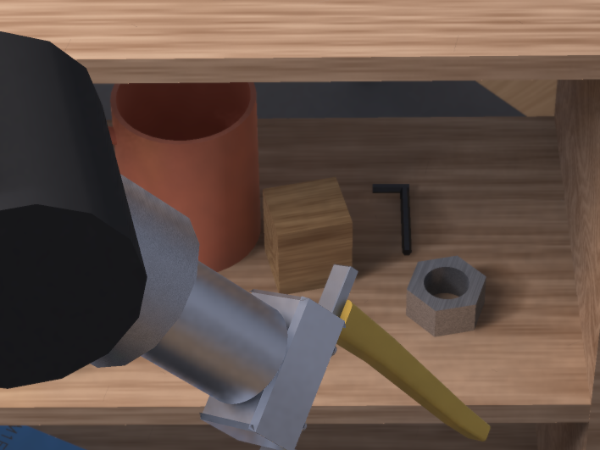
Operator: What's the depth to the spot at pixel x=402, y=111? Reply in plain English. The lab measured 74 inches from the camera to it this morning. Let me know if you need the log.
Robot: It's 74 inches.
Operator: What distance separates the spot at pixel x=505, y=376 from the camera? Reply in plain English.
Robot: 50 inches.
